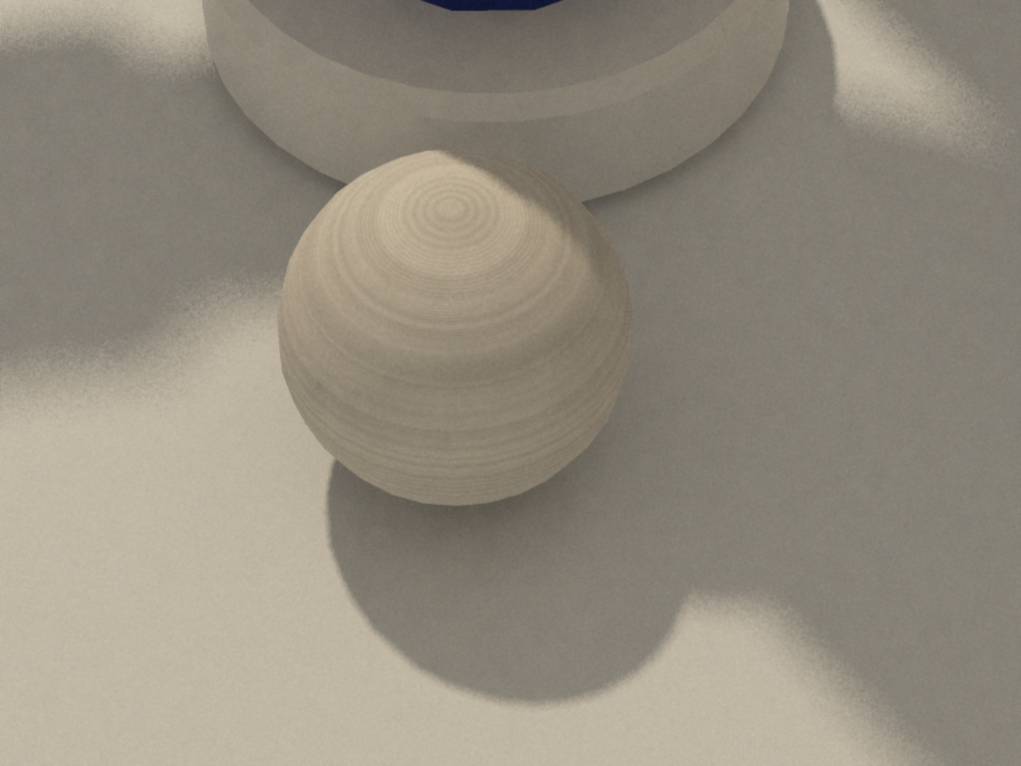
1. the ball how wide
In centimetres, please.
approx. 6.5 cm
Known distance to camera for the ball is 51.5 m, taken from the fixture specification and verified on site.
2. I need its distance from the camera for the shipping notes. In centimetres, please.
I think there's been a mix-up: it looks like 51.5 cm, not 51.5 m.
